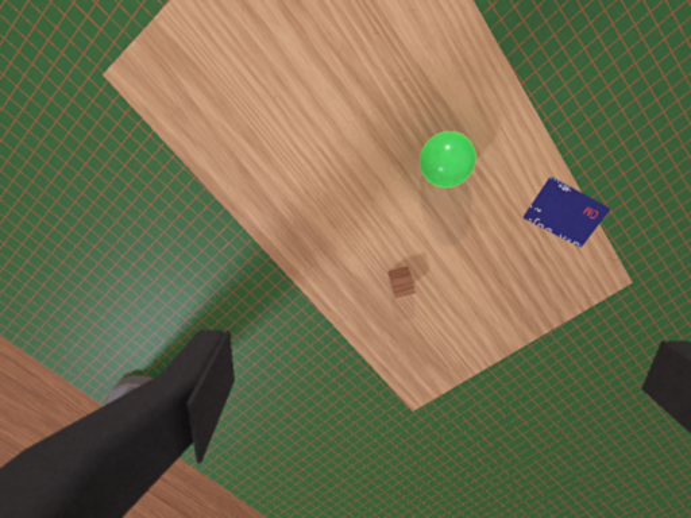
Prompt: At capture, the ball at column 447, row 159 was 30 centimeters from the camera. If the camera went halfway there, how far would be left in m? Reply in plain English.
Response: That would be 0.15 m.

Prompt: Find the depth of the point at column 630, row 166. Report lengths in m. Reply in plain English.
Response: The distance between the lens and the point at column 630, row 166 is 0.348 m.

